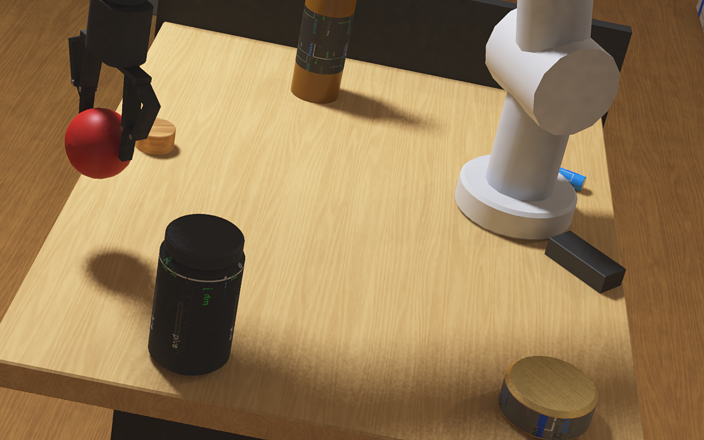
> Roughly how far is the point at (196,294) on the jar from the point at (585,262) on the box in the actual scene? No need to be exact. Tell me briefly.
My estimate is 47 cm.
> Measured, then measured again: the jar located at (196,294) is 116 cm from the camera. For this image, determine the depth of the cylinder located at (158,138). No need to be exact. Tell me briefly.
The depth is 151 cm.
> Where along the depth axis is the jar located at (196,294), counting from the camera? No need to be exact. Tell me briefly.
Depth: 116 cm.
